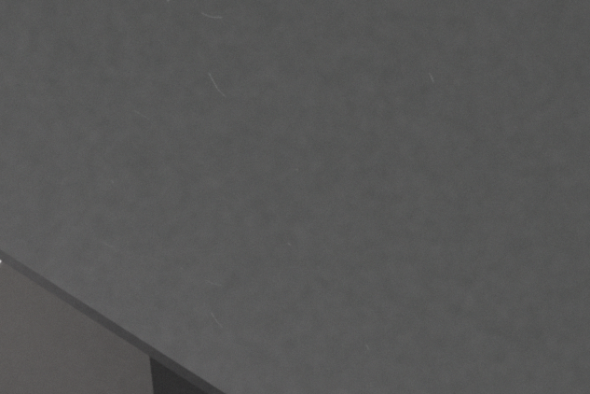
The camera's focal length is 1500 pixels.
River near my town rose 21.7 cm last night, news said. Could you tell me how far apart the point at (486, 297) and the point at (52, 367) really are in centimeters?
Roughly 27.9 cm
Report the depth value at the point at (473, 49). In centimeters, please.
Roughly 21.8 cm
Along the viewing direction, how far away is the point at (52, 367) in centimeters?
Roughly 52.6 cm
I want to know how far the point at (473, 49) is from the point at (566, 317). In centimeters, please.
Roughly 6.8 cm
